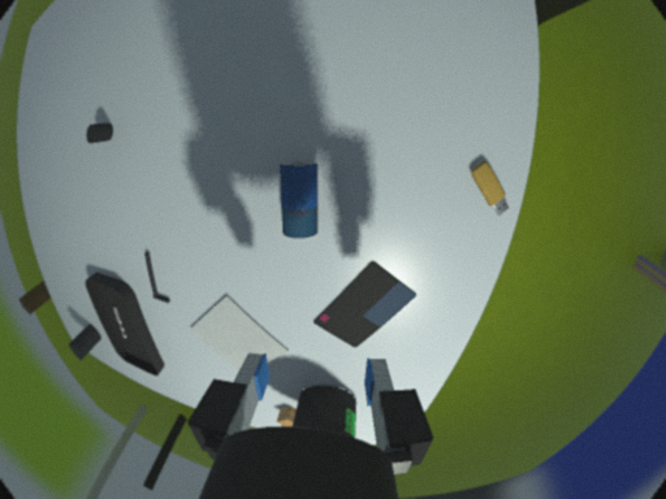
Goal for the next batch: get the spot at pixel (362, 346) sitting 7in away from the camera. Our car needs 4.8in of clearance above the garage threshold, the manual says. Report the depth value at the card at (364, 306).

approx. 8.6in

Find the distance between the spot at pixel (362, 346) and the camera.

approx. 9.4in

